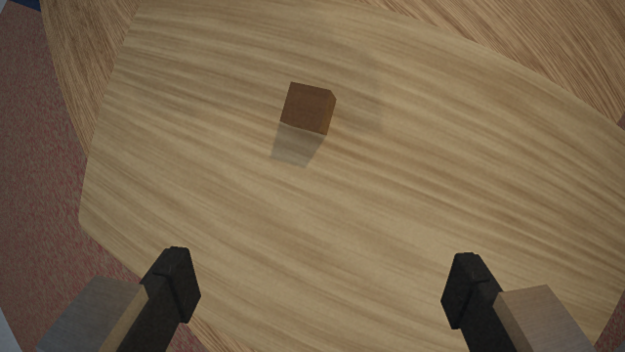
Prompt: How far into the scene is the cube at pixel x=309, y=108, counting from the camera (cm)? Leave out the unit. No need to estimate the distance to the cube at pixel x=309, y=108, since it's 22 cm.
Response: 22

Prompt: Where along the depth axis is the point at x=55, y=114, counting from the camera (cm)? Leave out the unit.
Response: 175.2

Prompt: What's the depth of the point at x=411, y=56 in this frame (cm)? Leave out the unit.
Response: 23.2

